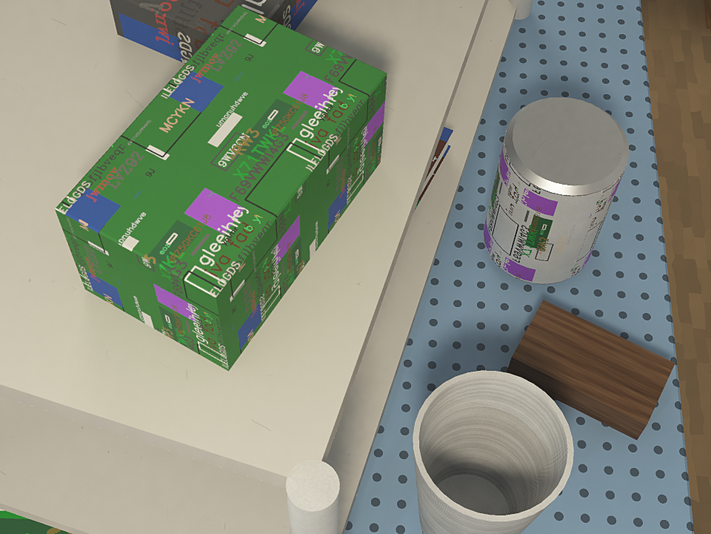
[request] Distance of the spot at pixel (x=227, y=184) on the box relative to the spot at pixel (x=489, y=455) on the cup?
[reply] about 279 mm
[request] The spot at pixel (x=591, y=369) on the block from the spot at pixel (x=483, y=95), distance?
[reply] about 230 mm
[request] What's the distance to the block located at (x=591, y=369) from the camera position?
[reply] about 659 mm
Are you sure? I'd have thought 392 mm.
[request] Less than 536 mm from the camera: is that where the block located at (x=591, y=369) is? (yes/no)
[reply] no
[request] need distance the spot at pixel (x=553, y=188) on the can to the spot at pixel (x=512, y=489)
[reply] about 175 mm
